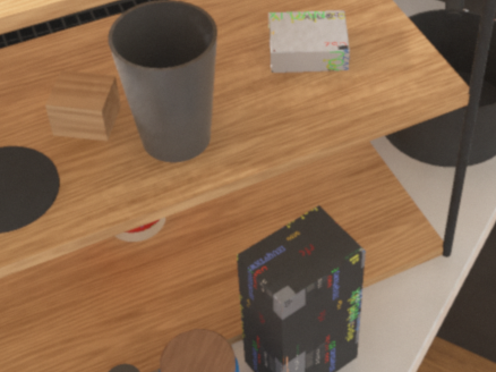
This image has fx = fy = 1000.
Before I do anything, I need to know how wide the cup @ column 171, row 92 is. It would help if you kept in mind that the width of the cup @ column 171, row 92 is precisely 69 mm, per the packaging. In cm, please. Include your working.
Actual size ≈ 6.9 cm (as stated)
There's nothing to calculate: the width is 6.9 cm.
